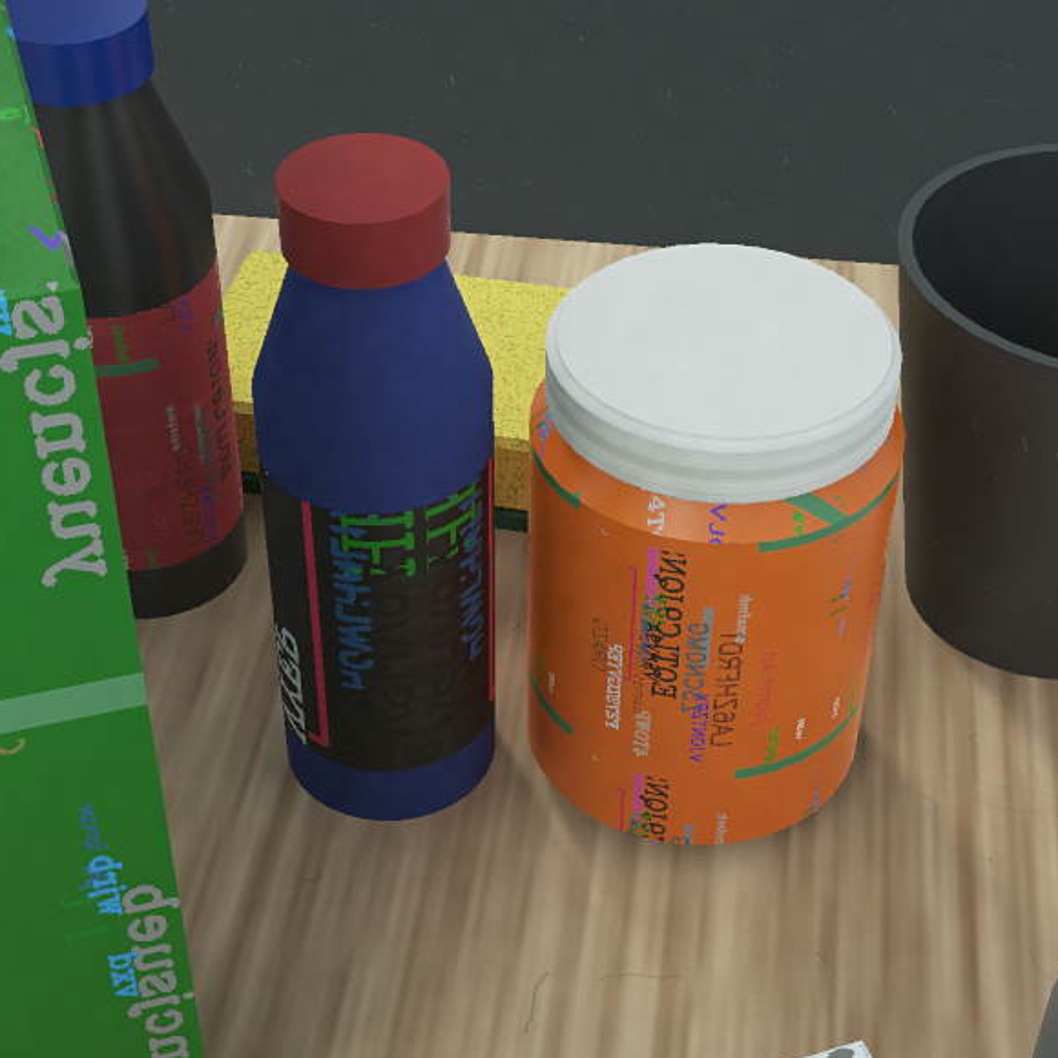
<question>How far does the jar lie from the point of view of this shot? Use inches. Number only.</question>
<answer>14.6</answer>
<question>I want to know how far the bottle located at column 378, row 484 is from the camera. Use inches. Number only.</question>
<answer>14.9</answer>
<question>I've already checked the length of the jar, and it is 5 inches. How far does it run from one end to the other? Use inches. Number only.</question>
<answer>5</answer>
